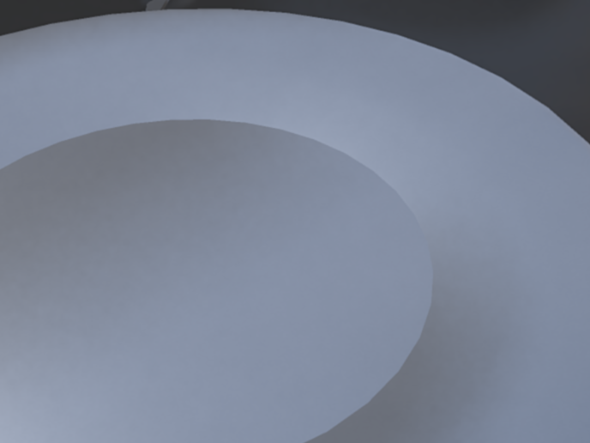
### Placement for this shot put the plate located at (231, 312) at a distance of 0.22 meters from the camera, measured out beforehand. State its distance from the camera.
No need to estimate: it's 0.22 meters.

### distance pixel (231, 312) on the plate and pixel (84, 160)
Straight line: 0.08 meters.

